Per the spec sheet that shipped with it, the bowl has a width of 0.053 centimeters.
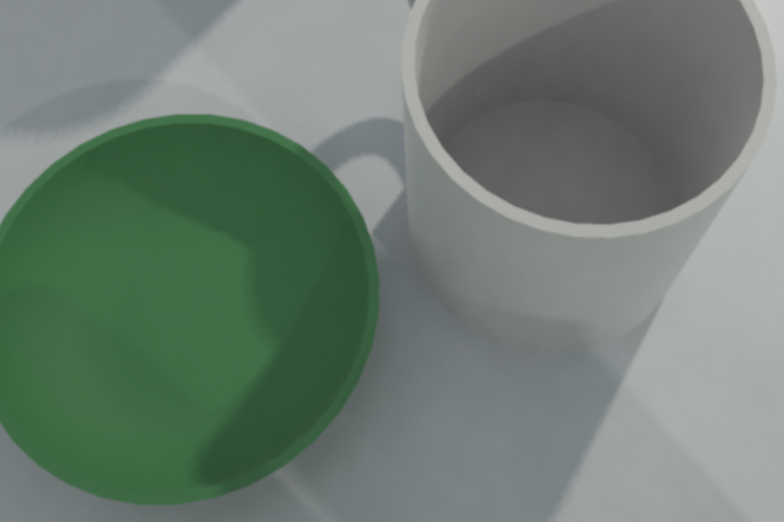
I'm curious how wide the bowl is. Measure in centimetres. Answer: 0.053 centimeters can't be right. It looks like about 11.3 centimeters.
